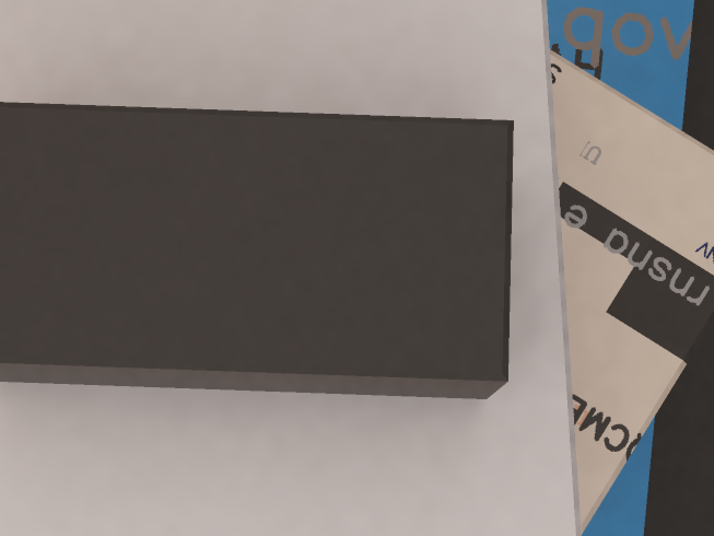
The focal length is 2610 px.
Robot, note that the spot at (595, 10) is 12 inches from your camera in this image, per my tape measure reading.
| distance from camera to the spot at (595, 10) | 12 inches |
